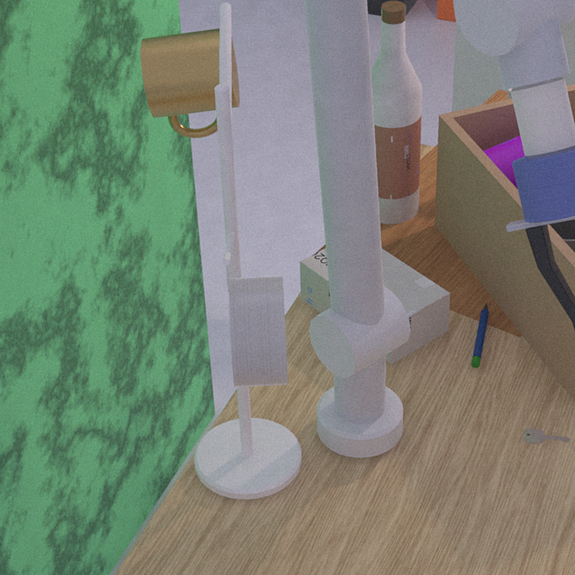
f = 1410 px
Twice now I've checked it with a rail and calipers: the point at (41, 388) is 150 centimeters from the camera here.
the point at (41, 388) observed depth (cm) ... 150
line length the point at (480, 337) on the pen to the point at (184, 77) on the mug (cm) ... 39
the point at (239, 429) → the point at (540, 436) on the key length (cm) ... 26
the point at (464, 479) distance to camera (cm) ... 117
